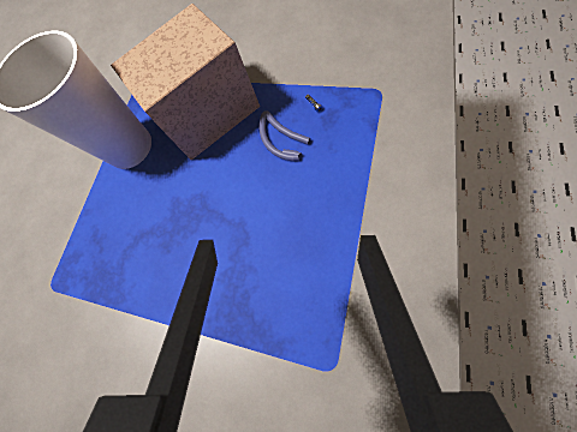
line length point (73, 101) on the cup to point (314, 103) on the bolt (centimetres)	20.6
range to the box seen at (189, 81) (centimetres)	24.5
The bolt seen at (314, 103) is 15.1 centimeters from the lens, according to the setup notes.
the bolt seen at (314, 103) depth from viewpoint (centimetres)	15.1
